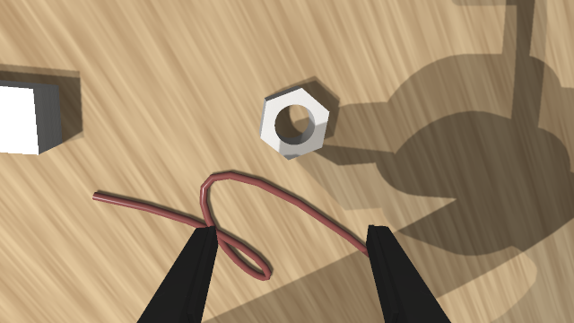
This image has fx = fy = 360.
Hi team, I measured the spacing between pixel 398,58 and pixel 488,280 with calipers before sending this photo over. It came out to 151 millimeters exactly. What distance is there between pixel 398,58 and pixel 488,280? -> 151 millimeters, going by the figure you gave.
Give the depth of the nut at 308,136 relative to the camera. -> The depth is 172 millimeters.
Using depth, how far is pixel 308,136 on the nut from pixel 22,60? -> I get 133 millimeters.
